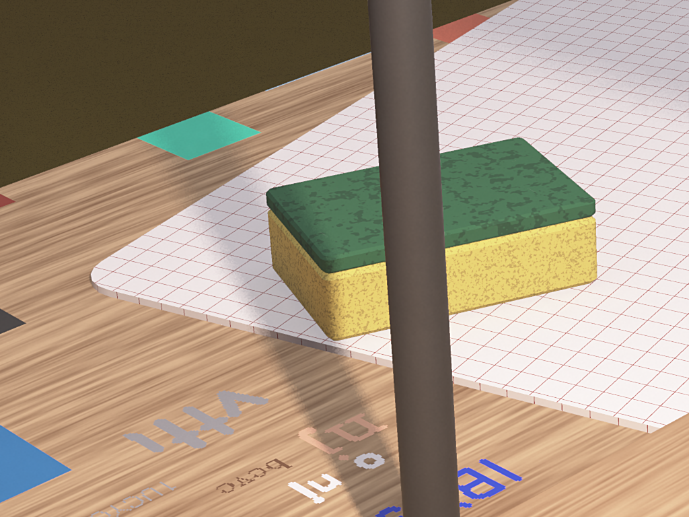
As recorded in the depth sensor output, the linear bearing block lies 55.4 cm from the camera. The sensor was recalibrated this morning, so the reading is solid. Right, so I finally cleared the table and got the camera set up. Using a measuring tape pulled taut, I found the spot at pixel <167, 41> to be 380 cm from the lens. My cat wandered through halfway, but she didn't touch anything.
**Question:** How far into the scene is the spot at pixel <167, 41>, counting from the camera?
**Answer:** 380 cm.

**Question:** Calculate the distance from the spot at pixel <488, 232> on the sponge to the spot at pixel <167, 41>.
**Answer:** 297.8 cm.

